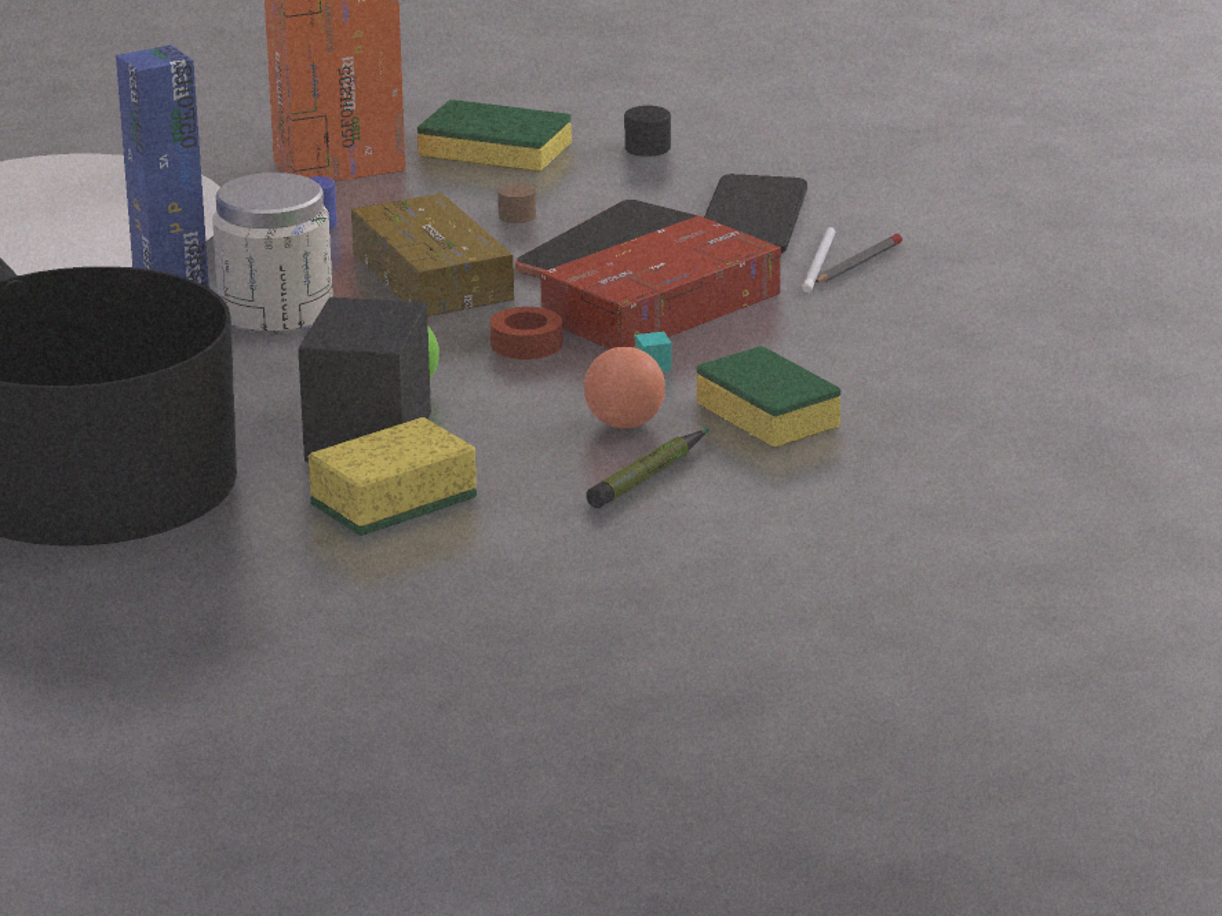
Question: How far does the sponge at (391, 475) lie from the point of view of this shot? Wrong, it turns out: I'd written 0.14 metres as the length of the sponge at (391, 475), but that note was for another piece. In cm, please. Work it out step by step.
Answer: True span ≈ 11.3 cm
Edges: (312, 501), (475, 449)
Span in the image = √((475 - 312)² + (501 - 449)²) = 171 px
Focal length ≈ 3470 px
Distance = focal length · true span / span in the image = 3470 · 11.3 / 171 = 229.3 cm
